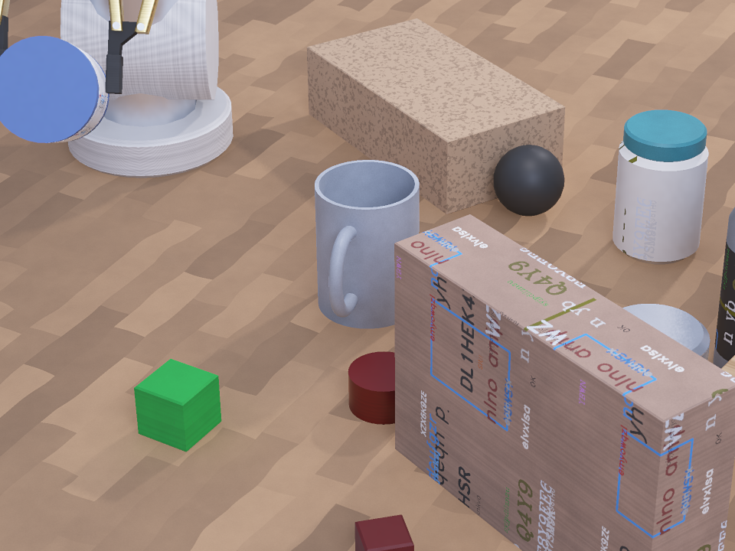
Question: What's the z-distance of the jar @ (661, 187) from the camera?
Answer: 129.6cm

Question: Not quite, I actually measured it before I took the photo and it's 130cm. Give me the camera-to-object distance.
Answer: 130cm

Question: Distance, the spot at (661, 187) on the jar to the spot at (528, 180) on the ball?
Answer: 11.7cm

